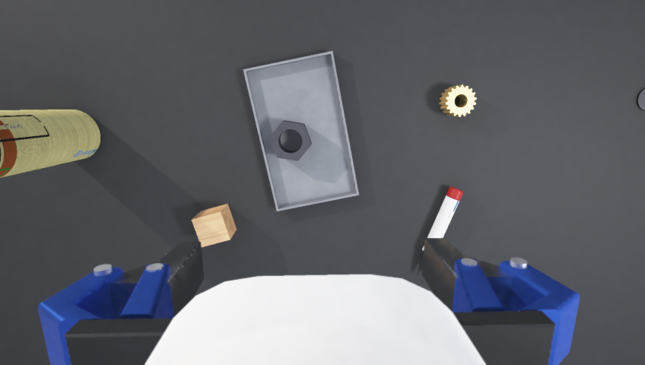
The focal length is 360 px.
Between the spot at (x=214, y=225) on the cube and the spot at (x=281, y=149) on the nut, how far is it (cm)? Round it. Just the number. 11
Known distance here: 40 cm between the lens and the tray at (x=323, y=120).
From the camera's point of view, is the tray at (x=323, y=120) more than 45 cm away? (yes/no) no
